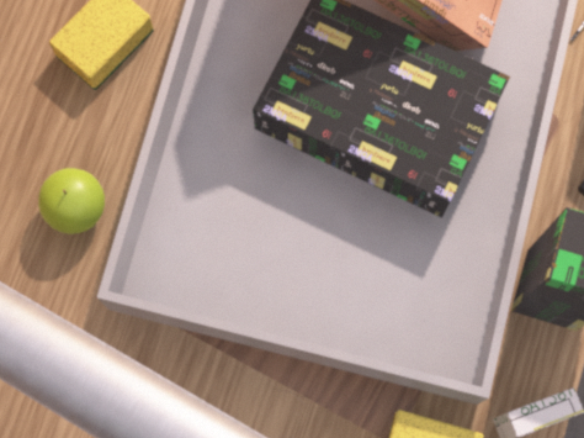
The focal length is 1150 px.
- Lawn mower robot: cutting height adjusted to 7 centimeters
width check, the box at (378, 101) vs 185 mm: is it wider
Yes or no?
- Yes.
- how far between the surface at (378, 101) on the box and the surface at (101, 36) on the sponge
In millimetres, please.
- 309 mm.
